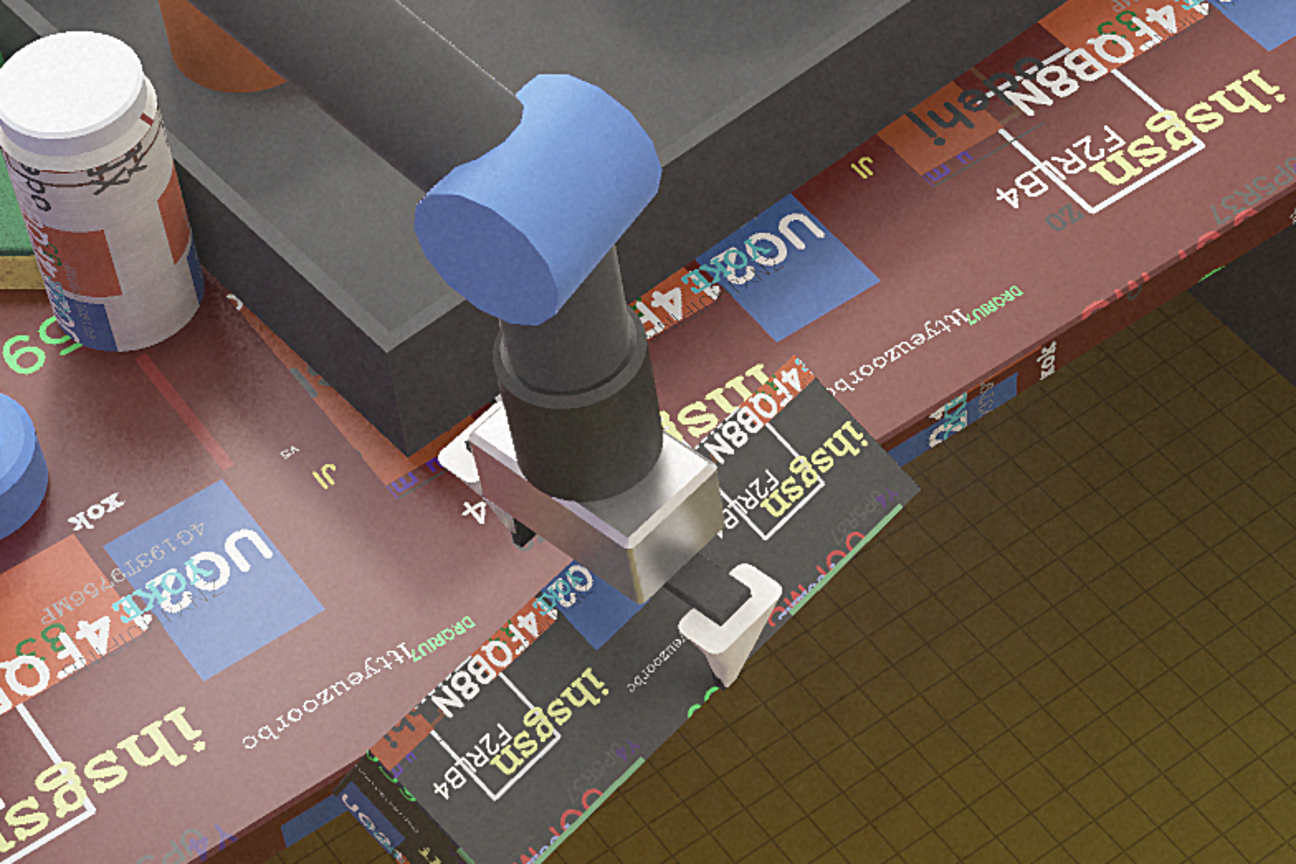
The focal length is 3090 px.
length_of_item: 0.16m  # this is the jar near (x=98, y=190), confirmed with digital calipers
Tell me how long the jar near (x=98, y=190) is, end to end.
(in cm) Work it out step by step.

Actual size ≈ 16.0 cm (your figure)
Answer: 16.0 cm
